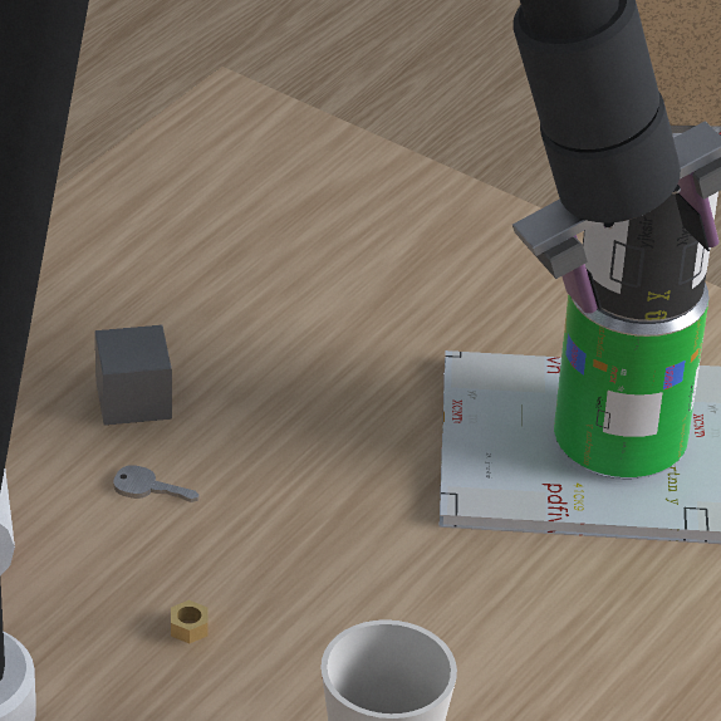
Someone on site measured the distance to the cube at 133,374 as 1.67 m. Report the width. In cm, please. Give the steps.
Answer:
Depth = 167.0 cm (as stated)
Endpoints: (95, 378), (170, 371)
Apparent span = sqrt((170 - 95)^2 + (378 - 371)^2) = 75 px
Focal length: about 3010 px
Real span = depth * apparent span / focal length = 167.0 * 75 / 3010 = 4.2 cm
